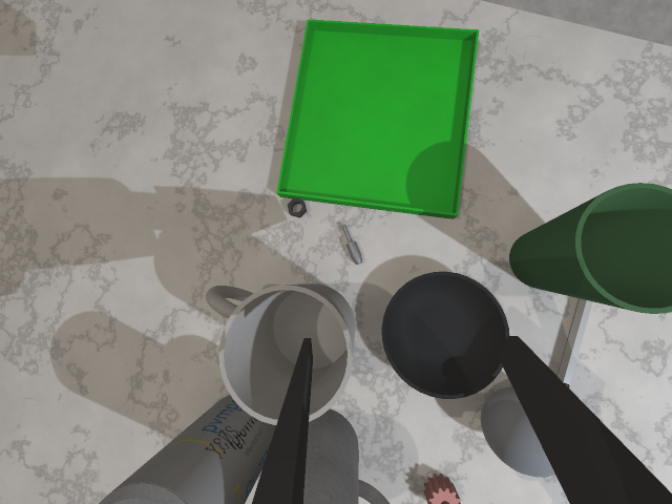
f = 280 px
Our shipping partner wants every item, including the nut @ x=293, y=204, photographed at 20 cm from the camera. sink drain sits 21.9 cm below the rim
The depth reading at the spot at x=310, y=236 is 26.6 cm.
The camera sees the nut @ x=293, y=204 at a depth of 26.7 cm.
